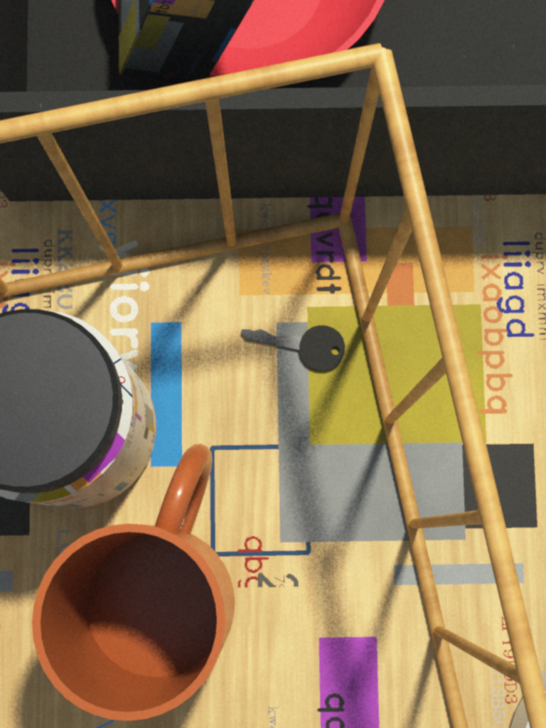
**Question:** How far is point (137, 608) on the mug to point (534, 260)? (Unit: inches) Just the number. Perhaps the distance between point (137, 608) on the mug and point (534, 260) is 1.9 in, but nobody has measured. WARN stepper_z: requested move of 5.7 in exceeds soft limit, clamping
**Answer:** 9.6

